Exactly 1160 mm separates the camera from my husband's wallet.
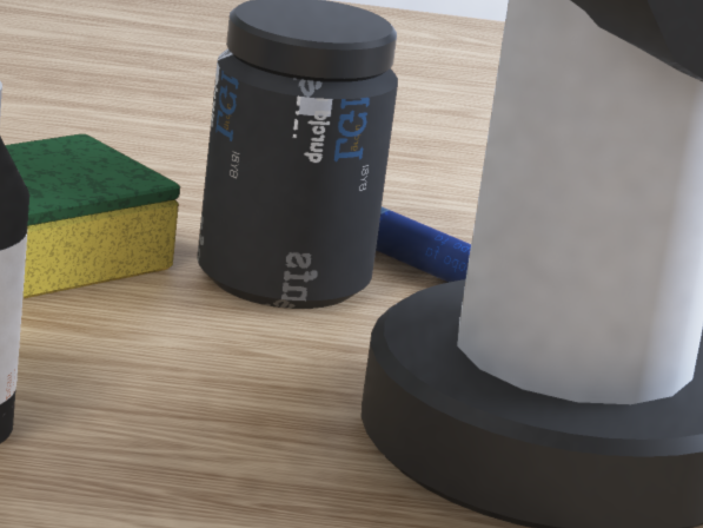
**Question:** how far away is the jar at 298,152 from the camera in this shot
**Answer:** 820 mm from the camera.

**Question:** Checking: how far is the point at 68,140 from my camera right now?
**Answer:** 890 mm or so.

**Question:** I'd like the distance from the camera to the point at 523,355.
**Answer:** Its depth is about 718 mm.

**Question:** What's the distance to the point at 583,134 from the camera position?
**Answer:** 687 mm from the camera.

